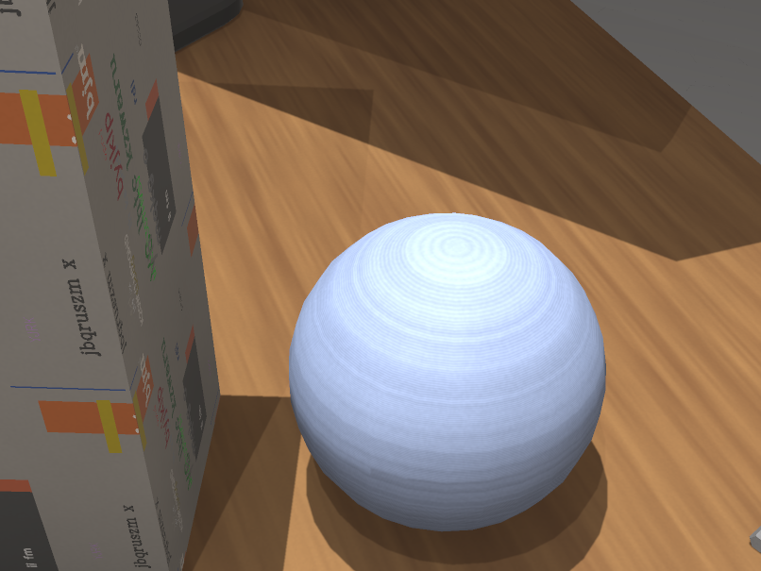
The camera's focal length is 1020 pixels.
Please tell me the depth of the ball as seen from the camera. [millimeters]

Close to 184 millimetres.

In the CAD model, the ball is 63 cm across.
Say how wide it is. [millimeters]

That 63 cm doesn't fit this picture. I'd estimate 63 millimetres.

